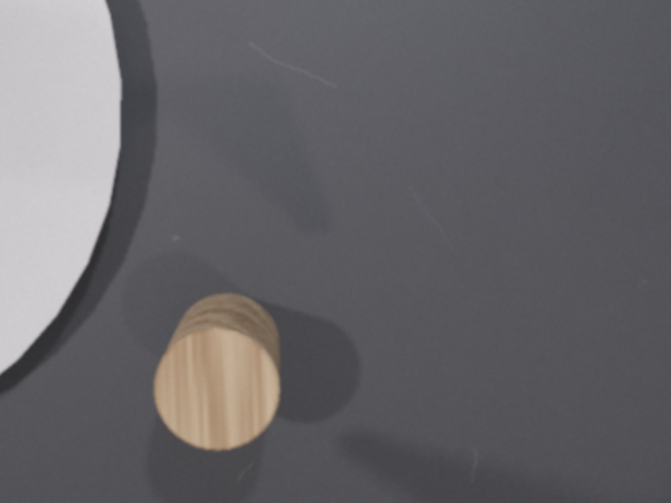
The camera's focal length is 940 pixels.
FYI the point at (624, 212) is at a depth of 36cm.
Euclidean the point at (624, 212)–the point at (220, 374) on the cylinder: 17cm.
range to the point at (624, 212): 36cm.
